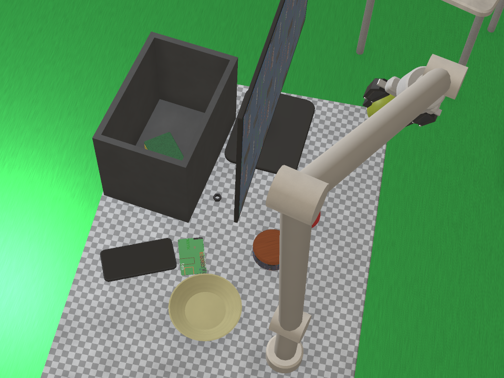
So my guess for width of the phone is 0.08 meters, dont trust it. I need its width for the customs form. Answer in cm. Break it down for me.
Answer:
Distance ≈ 184.1 cm
Endpoints: (135, 243), (141, 275)
Apparent span = √((141 − 135)² + (275 − 243)²) = 33 px
Focal length ≈ 880 px
True span = distance × apparent span ÷ focal length = 184.1 × 33 ÷ 880 = 6.9 cm
